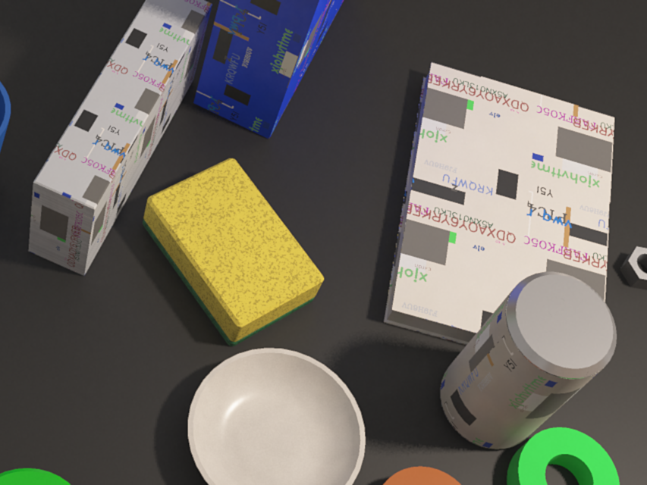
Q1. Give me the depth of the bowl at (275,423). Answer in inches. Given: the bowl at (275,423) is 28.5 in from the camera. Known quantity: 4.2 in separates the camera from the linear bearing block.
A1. 28.5 in.

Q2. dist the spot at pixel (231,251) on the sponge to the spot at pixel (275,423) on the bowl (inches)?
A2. 4.3 in.

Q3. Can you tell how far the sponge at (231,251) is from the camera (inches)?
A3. 29.3 in.

